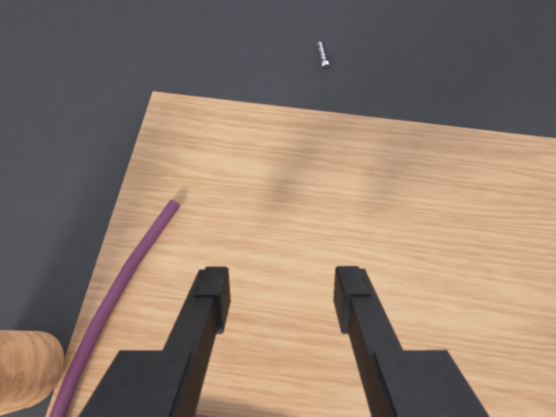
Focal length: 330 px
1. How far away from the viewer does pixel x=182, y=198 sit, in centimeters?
19 centimetres
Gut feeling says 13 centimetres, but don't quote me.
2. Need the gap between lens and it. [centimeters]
19 centimetres
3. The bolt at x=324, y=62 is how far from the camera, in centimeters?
22 centimetres
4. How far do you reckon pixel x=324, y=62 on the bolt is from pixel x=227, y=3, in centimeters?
9 centimetres
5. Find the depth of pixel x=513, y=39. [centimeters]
24 centimetres
